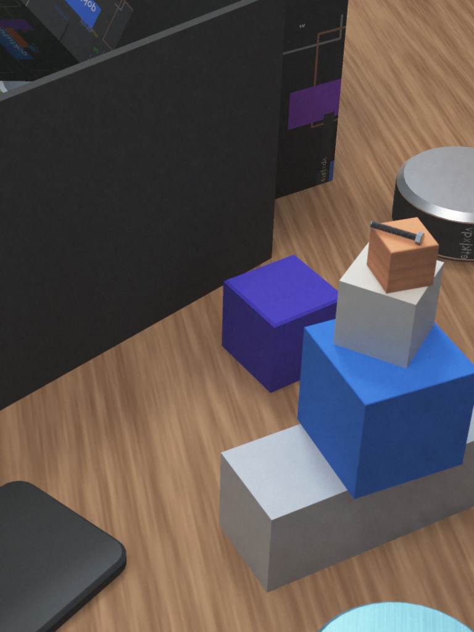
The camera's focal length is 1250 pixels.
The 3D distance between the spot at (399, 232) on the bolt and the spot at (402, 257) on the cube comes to 10 millimetres.
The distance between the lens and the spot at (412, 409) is 512 millimetres.
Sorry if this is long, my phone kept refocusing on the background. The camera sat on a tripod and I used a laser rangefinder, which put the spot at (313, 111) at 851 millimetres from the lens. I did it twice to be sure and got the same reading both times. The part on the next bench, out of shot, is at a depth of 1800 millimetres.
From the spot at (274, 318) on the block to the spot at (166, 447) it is 92 millimetres.
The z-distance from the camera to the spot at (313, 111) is 851 millimetres.
